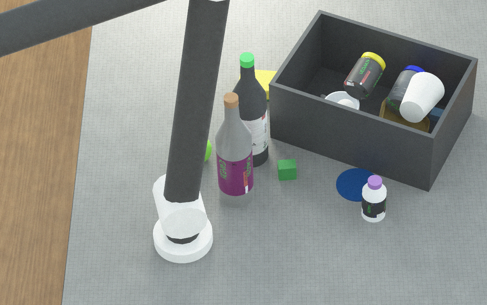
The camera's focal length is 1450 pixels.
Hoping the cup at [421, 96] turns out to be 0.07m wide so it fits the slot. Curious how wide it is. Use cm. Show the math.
Depth ≈ 307.8 cm
Opposite edges: (406, 91), (436, 104)
Span in the image = √((436 - 406)² + (104 - 91)²) = 33 px
Real span = depth × span in the image / focal length = 307.8 × 33 / 1450 = 7.0 cm
